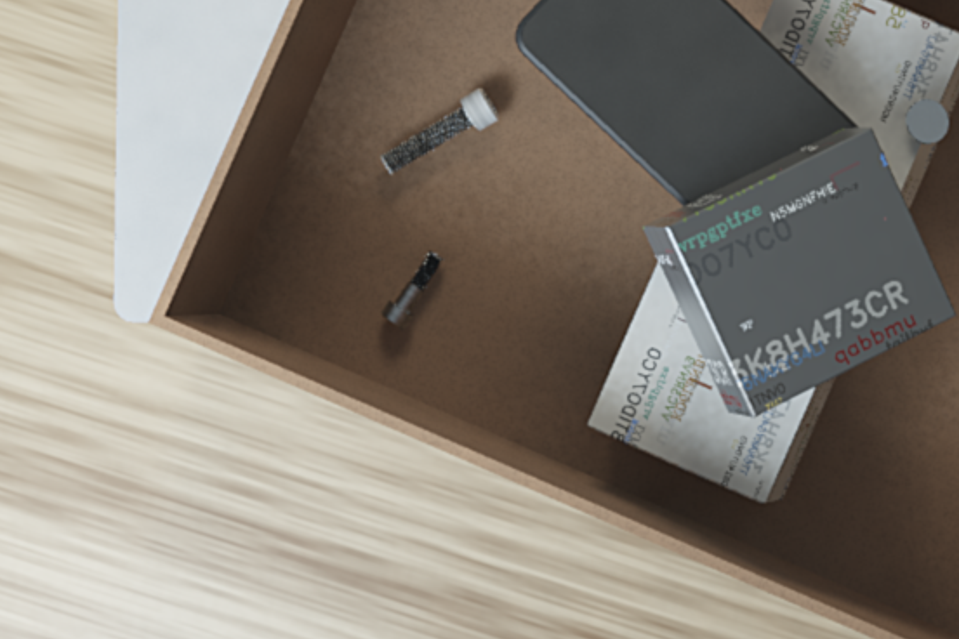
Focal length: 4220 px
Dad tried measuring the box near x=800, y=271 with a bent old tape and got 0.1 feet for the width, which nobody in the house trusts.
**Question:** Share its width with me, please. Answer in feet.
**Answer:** 0.3 feet.

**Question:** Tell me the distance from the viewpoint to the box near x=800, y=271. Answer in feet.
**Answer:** 5.4 feet.

